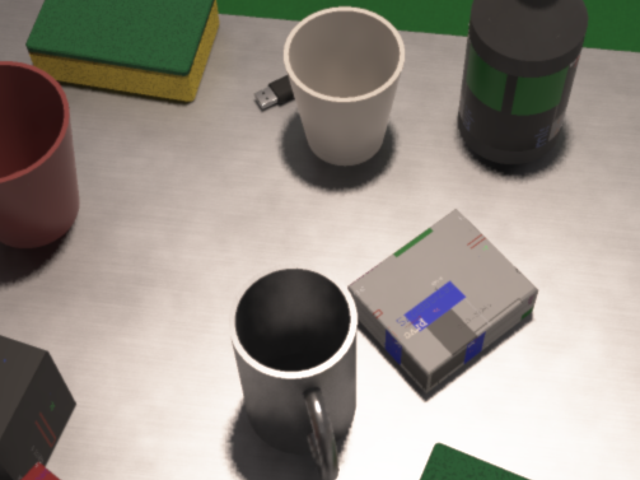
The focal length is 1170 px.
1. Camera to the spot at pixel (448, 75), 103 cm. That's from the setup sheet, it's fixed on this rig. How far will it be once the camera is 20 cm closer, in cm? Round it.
83 cm
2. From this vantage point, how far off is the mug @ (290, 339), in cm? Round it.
87 cm
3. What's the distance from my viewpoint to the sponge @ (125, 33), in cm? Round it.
101 cm
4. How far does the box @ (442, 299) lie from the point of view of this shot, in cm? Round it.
88 cm
